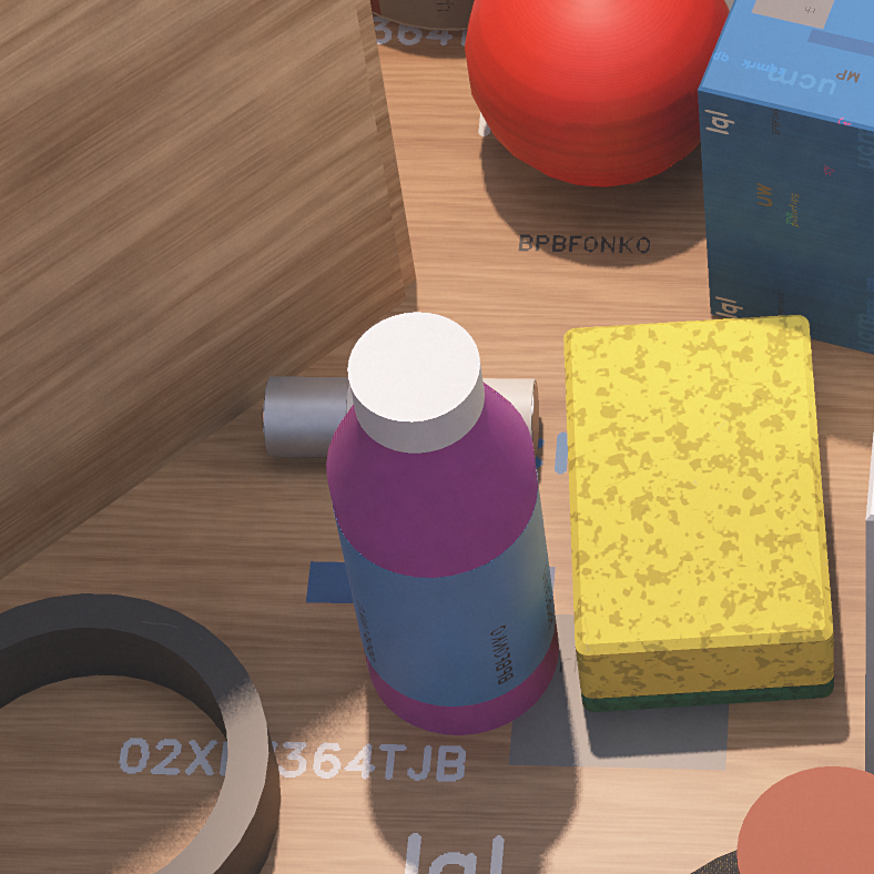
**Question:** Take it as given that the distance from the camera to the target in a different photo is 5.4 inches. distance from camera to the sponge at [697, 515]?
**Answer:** About 38.1 inches from the camera.

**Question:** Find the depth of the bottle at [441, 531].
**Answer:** It's roughly 35.2 inches from the lens.

